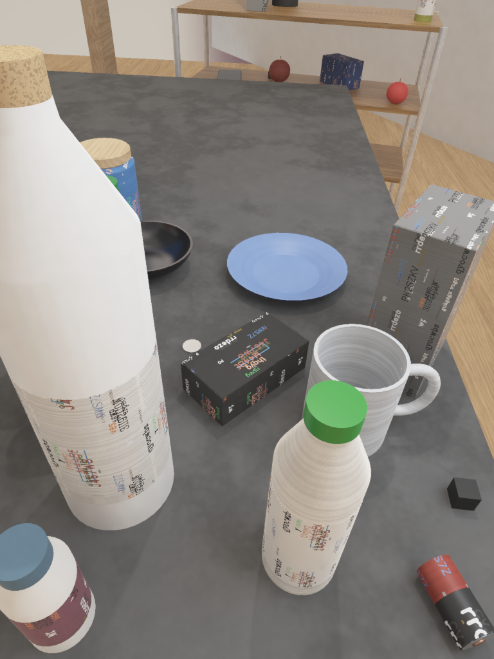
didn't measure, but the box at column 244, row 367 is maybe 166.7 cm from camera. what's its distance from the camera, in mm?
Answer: 432 millimetres
